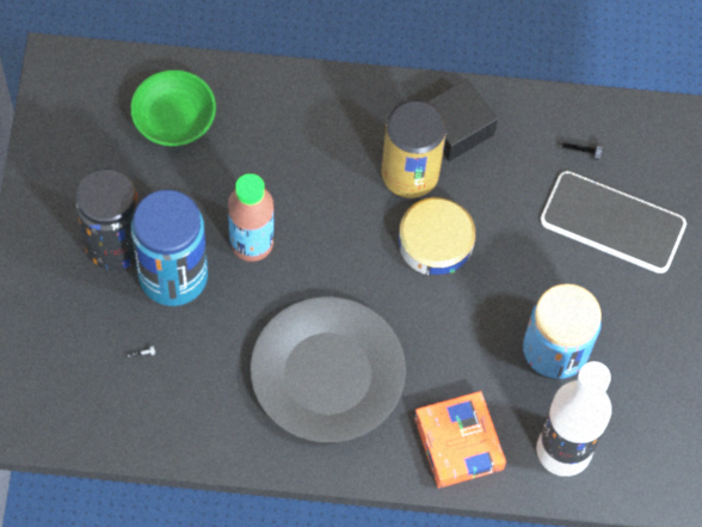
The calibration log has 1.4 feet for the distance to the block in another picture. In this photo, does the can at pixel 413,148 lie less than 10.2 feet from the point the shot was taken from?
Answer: Yes
